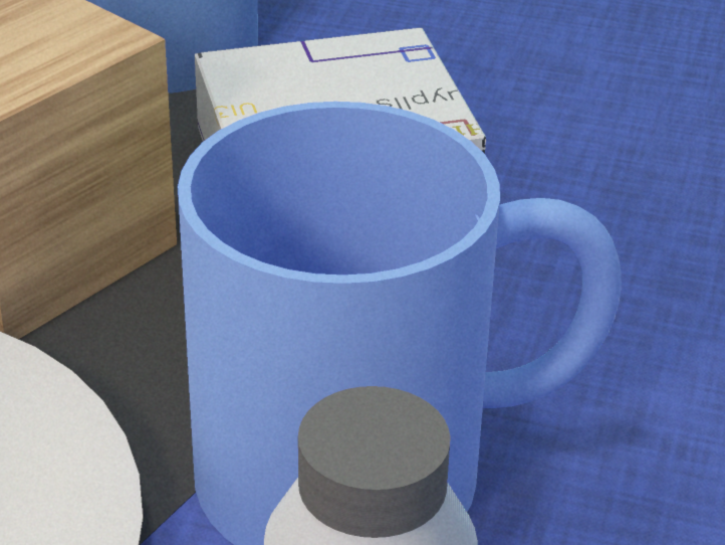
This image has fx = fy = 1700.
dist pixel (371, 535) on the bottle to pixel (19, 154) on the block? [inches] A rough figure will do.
8 inches
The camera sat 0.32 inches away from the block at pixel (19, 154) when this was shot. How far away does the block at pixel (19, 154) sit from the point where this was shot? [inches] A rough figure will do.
It looks closer to 19 inches, so I'd double-check that 0.32 inches.
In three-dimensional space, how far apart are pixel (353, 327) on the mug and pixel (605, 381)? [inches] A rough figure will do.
5 inches
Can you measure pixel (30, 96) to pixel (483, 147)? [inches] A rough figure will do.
6 inches
